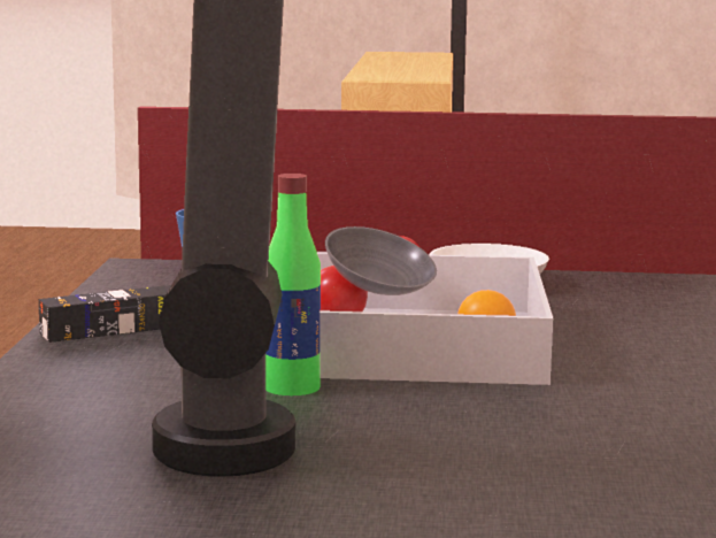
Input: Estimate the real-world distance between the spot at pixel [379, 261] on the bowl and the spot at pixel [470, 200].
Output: About 0.59 m.
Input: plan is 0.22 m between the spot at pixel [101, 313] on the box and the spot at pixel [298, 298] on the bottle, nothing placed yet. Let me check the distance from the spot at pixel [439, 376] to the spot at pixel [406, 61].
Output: Around 1.96 m, point to point.
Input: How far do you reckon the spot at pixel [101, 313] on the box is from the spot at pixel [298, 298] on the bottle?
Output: The distance is about 0.34 m.
